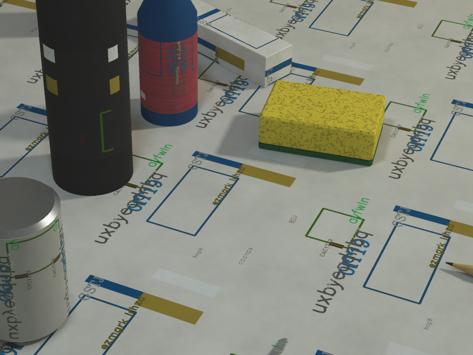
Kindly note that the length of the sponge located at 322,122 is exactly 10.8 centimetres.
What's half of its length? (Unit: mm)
54 mm.
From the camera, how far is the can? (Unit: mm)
730 mm.
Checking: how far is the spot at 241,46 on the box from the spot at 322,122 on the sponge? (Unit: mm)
157 mm.
